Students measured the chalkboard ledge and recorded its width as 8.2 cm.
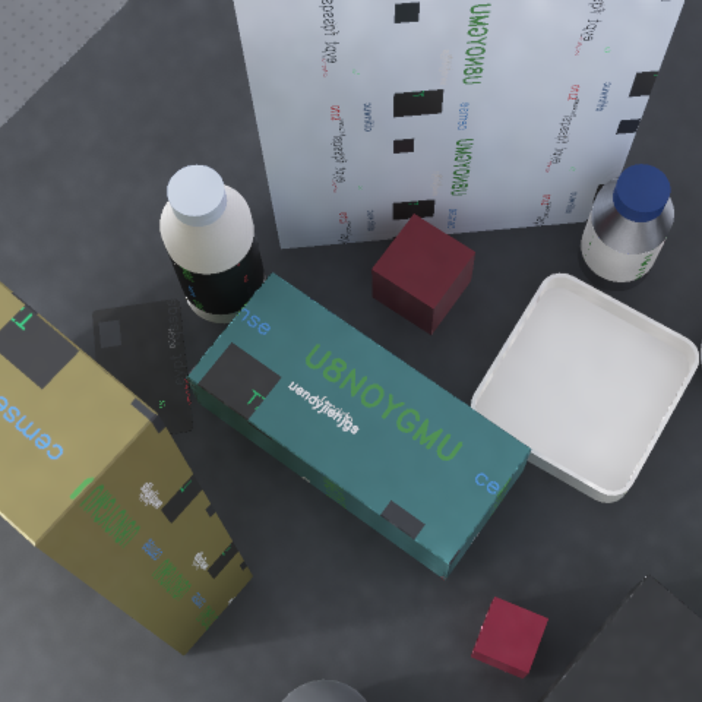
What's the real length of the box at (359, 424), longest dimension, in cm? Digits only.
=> 18.3
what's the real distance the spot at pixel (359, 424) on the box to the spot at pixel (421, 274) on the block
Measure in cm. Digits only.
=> 10.1
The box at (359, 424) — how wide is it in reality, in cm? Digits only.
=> 8.6
